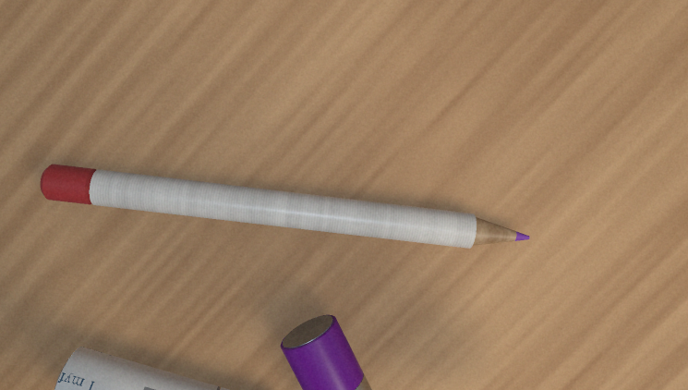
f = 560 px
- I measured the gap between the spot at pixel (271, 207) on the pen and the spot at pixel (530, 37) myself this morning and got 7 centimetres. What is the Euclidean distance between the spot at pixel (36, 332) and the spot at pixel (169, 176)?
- 5.1 centimetres
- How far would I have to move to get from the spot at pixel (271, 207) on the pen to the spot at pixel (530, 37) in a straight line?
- 7 centimetres
